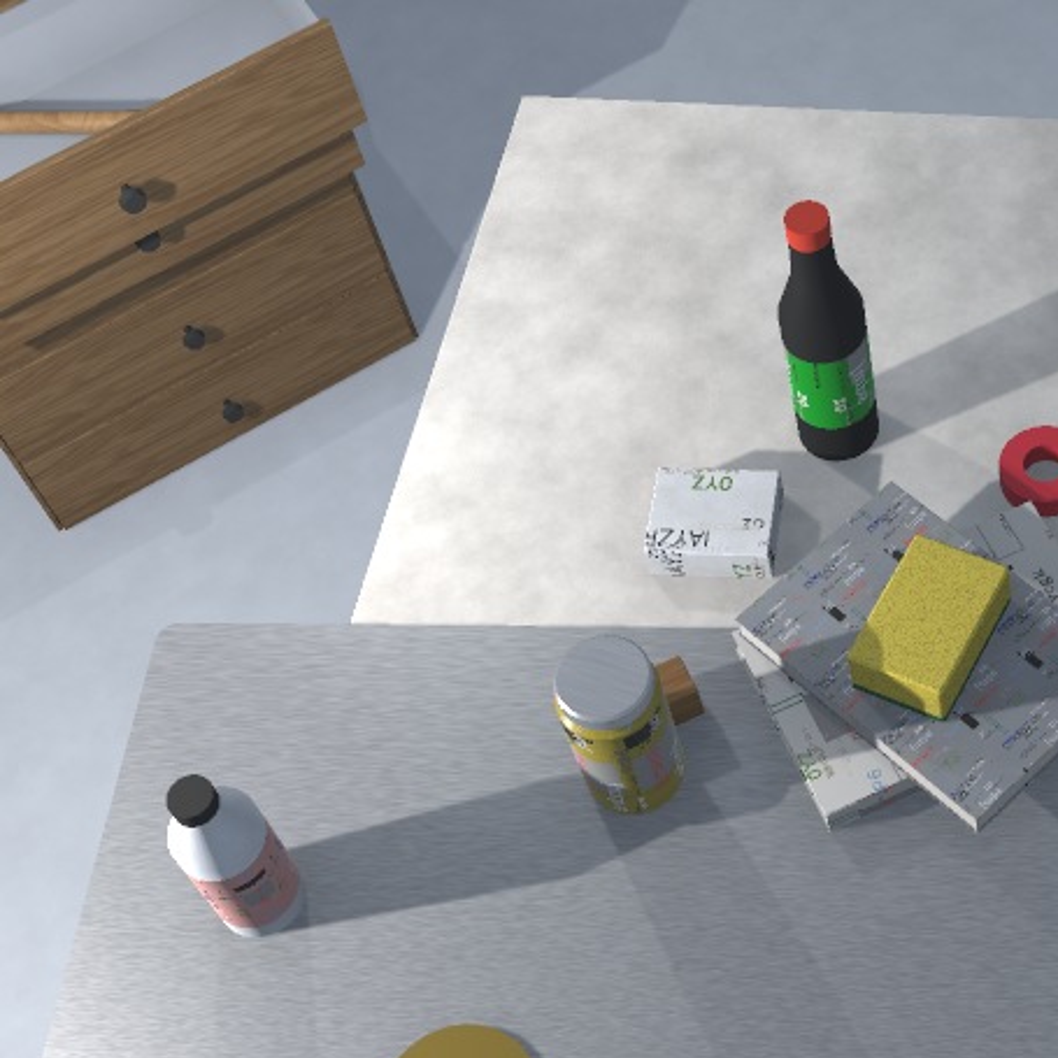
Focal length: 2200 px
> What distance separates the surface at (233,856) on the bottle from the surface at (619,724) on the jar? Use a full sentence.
The direct distance between the surface at (233,856) on the bottle and the surface at (619,724) on the jar works out to 0.25 m.
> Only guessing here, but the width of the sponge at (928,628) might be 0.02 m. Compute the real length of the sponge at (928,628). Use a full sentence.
The span of the sponge at (928,628) along its longest direction is 0.11 m.
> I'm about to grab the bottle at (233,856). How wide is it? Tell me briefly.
Edge to edge, the bottle at (233,856) spans 0.06 m.
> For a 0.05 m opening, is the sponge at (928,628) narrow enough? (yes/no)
No.
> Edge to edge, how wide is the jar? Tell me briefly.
The jar measures 0.07 m across.
